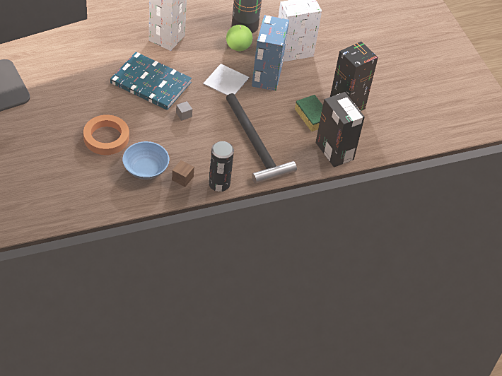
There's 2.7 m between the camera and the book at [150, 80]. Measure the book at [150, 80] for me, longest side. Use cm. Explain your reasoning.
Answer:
Distance = 270.0 cm, as given
Edge pixels: (121, 66), (180, 94)
Size in the image = √((180 − 121)² + (94 − 66)²) = 65 px
Focal length ≈ 1030 px
Actual size = distance × size in the image / focal length = 270.0 × 65 / 1030 = 17.0 cm
